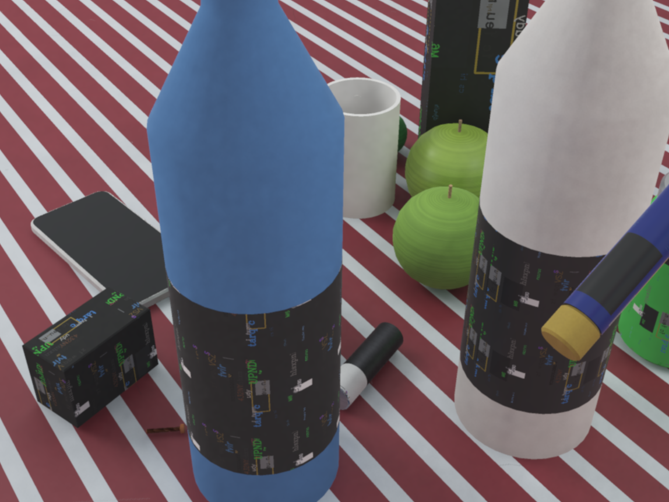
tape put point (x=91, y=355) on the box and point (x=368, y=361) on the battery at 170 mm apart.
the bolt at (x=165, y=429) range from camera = 538 mm
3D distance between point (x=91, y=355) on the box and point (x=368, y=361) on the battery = 170 mm
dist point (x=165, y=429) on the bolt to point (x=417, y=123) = 430 mm
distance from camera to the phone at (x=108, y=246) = 678 mm
